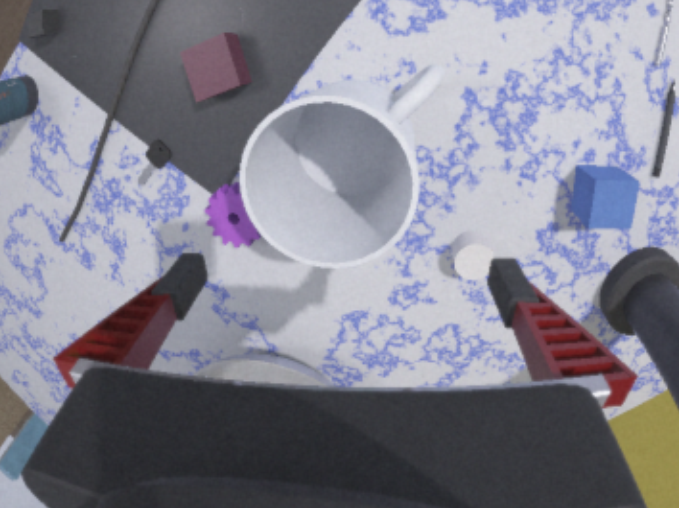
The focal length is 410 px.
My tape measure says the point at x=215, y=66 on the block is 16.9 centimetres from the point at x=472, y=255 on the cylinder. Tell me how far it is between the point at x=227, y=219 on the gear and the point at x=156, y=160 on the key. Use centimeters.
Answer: 6 centimetres
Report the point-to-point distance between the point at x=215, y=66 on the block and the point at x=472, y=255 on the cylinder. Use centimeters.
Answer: I'll go with the given 16.9 centimetres.
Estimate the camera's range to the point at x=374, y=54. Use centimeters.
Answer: It's 18.8 centimetres away.
